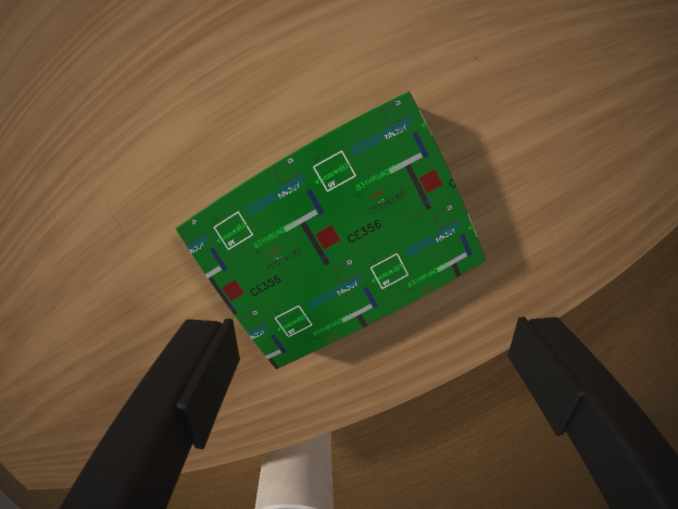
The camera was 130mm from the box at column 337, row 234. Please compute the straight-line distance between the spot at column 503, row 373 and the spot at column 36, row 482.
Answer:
1044mm
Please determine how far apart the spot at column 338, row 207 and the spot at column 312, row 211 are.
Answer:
10mm
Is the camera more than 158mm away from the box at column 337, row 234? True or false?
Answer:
false
